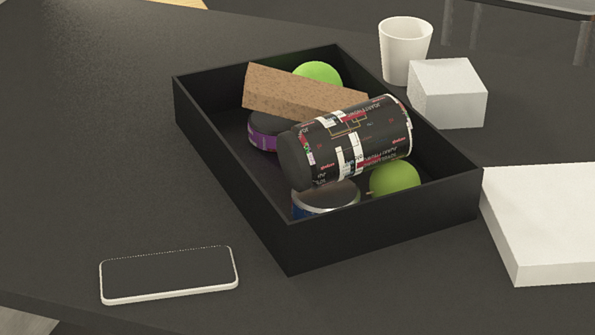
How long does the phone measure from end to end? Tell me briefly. Along its longest axis, the phone measures 15 cm.
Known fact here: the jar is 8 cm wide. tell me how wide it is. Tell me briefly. For the jar, the width is 8 cm.
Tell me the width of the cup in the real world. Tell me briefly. Width-wise, the cup comes in at 7 cm.
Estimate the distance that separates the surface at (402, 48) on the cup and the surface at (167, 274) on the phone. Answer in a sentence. The 3D distance between the surface at (402, 48) on the cup and the surface at (167, 274) on the phone comes to 57 cm.
